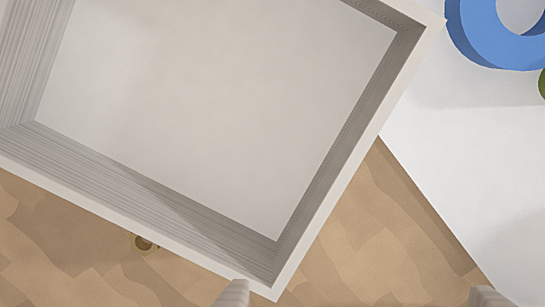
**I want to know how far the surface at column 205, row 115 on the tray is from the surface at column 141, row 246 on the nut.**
8.8 cm

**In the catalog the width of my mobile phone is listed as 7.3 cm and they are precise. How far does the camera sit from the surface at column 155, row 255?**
23.7 cm

